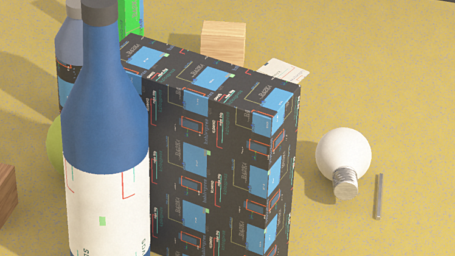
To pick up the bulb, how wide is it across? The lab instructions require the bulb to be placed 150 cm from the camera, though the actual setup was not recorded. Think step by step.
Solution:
Depth ≈ 119.5 cm
Edge pixels: (316, 151), (365, 172)
Apparent span = √((365 − 316)² + (172 − 151)²) = 53 px
Focal length ≈ 1150 px
Actual span = depth × apparent span / focal length = 119.5 × 53 / 1150 = 5.5 cm
